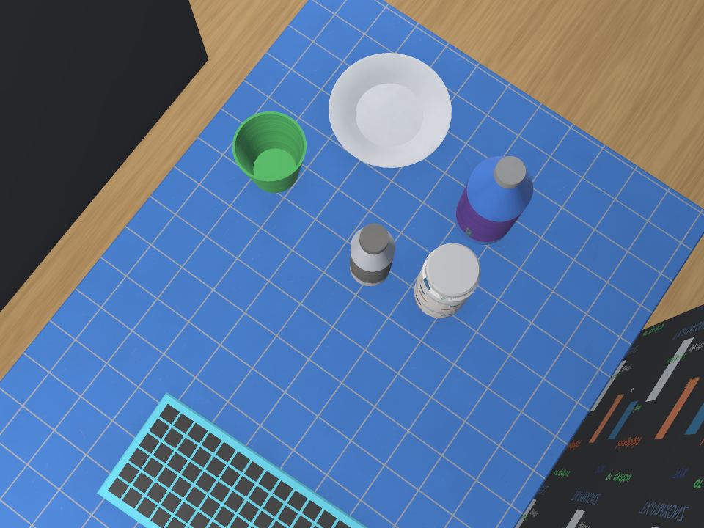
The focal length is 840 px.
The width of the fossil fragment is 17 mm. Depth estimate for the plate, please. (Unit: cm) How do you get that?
Real size ≈ 14.8 cm
Edge pixels: (328, 110), (451, 110)
Size in pixels = 451 − 328 = 123 px
Depth = focal length × real size / size in pixels = 840 × 14.8 / 123 = 101.1 cm
